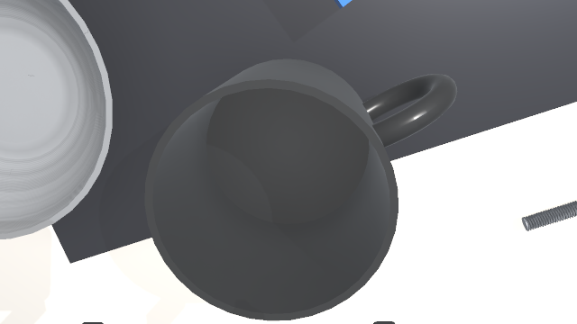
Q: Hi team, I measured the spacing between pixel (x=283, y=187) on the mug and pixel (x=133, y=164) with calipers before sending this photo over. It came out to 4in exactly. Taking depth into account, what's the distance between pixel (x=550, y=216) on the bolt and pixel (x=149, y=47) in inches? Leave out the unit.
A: 11
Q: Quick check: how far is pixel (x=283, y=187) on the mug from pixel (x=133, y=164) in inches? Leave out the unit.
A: 4
